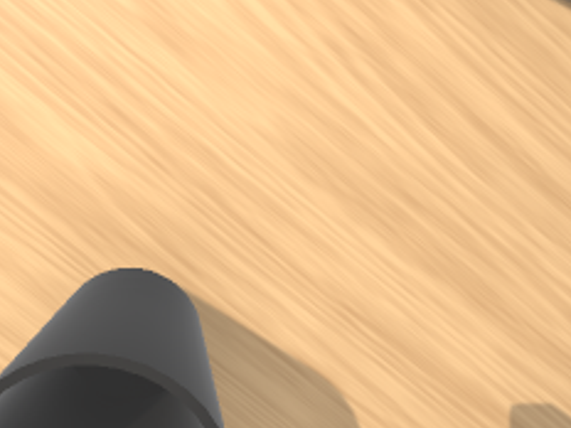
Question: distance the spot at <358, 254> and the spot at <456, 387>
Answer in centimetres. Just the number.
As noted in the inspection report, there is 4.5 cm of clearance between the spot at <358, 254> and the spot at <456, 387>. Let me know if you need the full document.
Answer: 4.5

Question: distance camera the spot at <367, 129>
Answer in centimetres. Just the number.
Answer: 22.4

